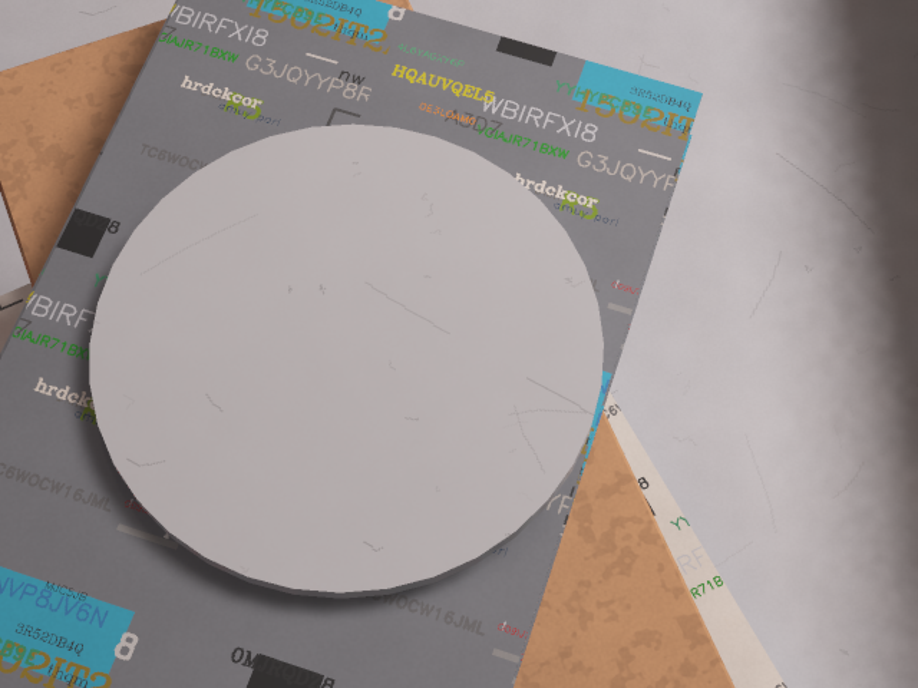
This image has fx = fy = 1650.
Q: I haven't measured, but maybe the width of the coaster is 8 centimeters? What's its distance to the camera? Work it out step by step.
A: Physical span ~ 10.0 cm
Edge pixels: (91, 361), (601, 361)
Span in the image = 601 - 91 = 510 px
Distance from the camera = focal length * physical span / span in the image = 1650 * 10.0 / 510 = 32.4 cm
